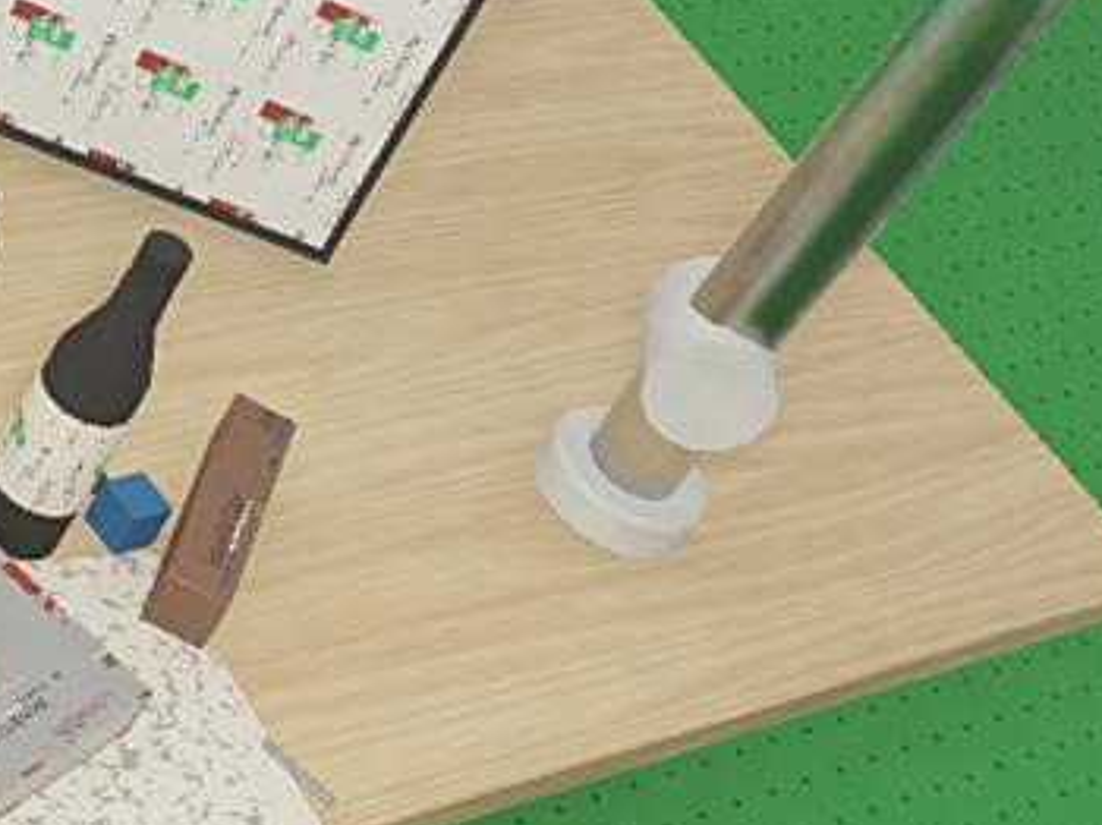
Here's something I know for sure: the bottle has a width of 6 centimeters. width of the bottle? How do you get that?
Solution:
Actual span ≈ 6.0 cm (your figure)
Answer: 6.0 cm
